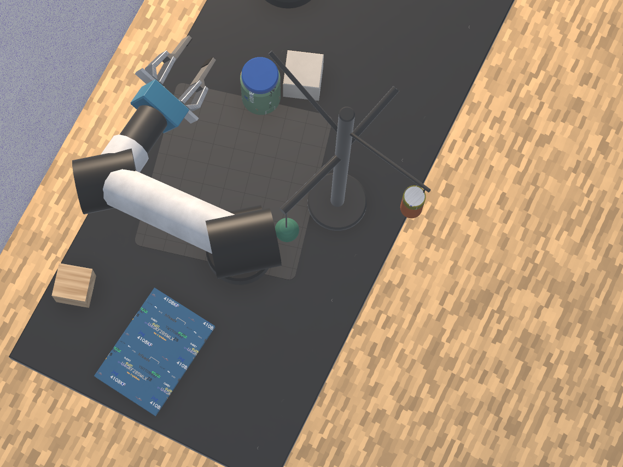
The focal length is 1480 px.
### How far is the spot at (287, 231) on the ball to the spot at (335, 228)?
0.18m

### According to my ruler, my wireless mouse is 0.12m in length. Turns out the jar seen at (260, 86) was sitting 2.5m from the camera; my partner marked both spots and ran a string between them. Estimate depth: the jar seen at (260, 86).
2.5m

